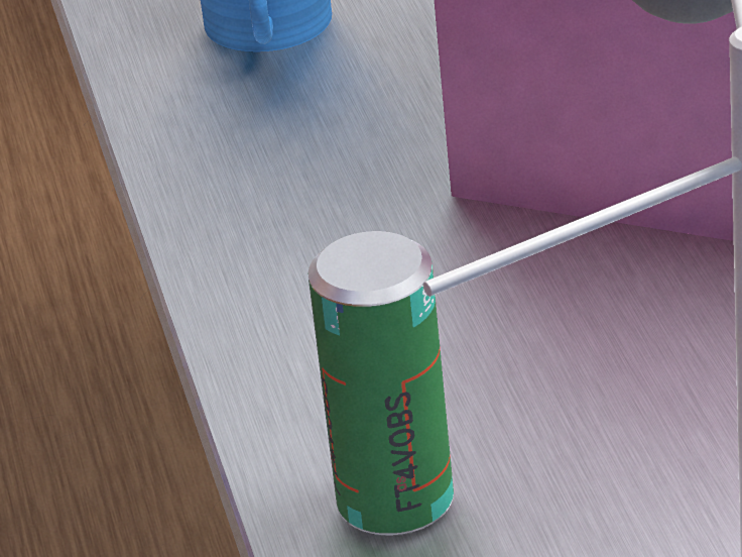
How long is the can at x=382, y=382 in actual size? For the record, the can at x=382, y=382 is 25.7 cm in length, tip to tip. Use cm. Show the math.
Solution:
True size = 25.7 cm (from the question)
No estimate is needed, so the answer is 25.7 cm.
